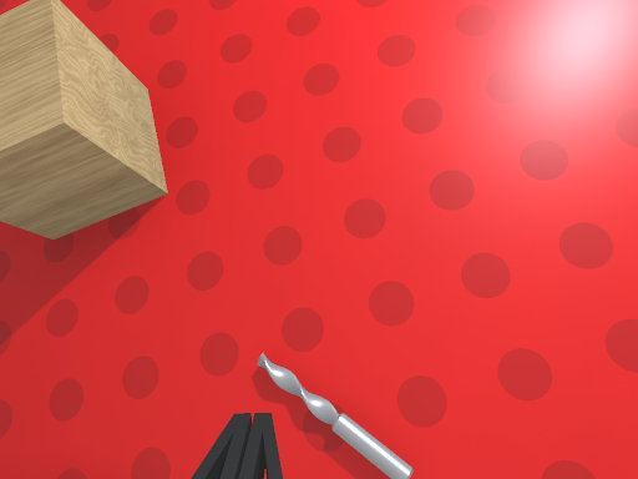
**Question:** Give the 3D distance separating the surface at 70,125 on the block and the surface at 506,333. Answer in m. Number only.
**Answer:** 0.164

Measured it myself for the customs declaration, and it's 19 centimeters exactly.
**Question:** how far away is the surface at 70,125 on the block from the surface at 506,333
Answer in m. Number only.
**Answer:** 0.19

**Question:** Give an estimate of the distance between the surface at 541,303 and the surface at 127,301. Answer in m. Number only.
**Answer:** 0.191

